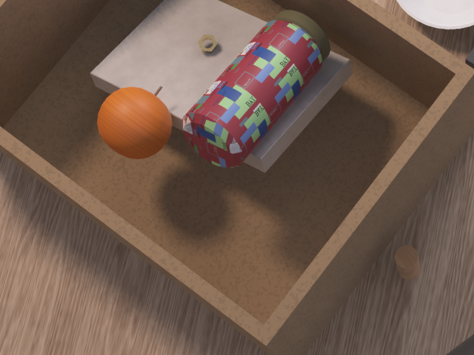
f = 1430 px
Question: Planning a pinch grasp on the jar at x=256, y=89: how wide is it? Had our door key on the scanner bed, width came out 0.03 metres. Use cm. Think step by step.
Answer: Depth: about 128.4 cm
Edge pixels: (230, 64), (284, 111)
Apparent size = sqrt((284 - 230)^2 + (111 - 64)^2) = 72 px
True size = depth * apparent size / focal length = 128.4 * 72 / 1430 = 6.5 cm
